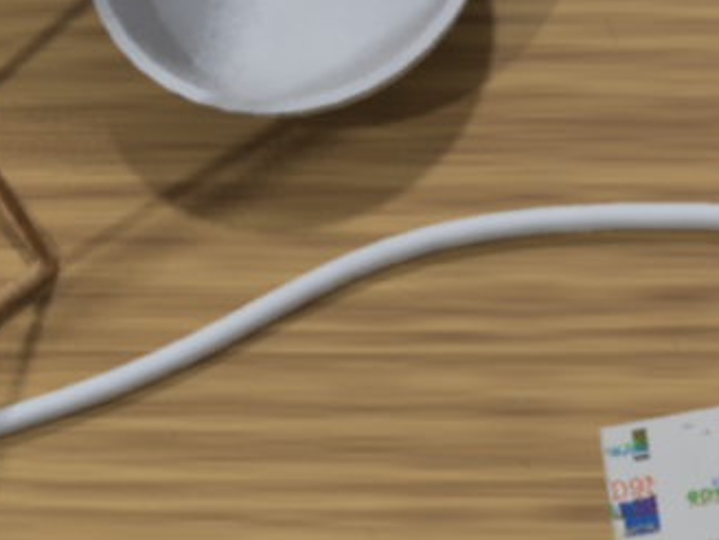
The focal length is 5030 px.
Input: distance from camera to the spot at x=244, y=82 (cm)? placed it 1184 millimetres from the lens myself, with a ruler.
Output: 118.4 cm
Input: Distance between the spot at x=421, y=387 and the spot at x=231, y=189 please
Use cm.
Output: ~7 cm
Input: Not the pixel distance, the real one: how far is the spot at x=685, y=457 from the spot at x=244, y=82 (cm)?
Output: ~16 cm
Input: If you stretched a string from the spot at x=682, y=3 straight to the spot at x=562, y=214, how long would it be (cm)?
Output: ~6.2 cm
